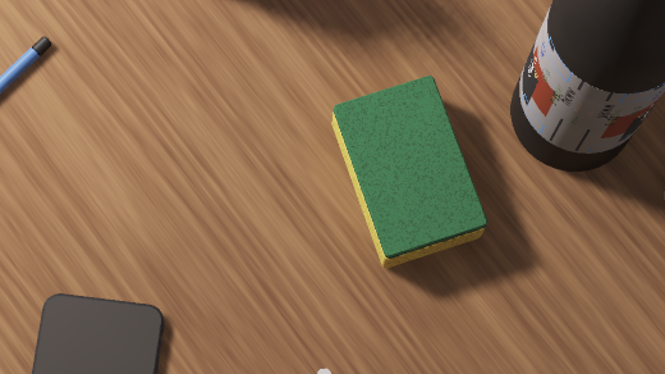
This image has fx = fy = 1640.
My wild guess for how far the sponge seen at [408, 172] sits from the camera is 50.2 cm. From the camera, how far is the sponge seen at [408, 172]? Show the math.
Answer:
Actual size ≈ 10.0 cm
Edges: (380, 91), (437, 250)
Apparent size = sqrt((437 - 380)^2 + (250 - 91)^2) = 169 px
Distance = focal length * actual size / apparent size = 1640 * 10.0 / 169 = 97.0 cm
